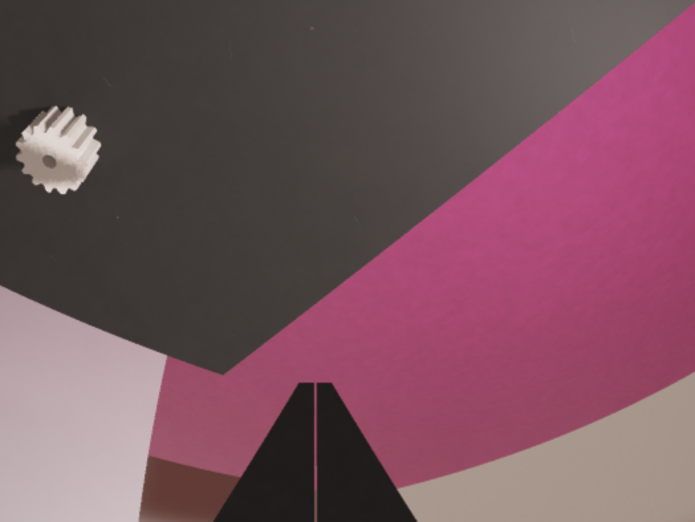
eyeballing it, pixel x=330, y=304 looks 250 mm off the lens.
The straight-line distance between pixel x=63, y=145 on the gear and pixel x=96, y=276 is 143 mm.
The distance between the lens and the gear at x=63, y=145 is 177 mm.
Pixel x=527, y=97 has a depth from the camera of 197 mm.
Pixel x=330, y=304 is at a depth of 1853 mm.
